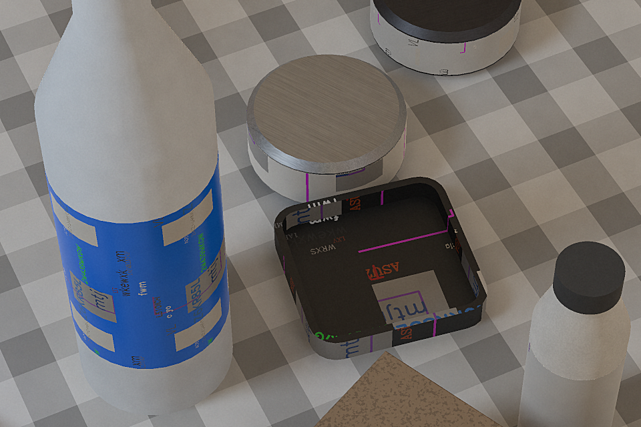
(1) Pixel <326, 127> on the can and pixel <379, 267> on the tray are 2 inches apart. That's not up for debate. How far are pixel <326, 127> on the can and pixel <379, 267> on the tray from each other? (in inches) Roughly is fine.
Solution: 2 inches
